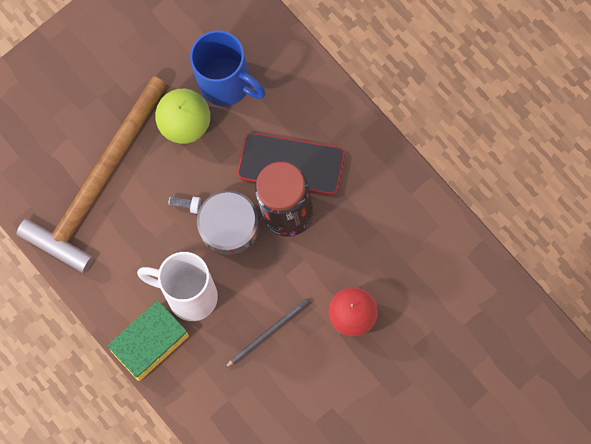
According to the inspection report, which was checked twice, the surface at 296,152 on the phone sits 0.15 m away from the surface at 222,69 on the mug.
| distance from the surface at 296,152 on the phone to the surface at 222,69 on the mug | 0.15 m |
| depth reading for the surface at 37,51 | 3.08 m |
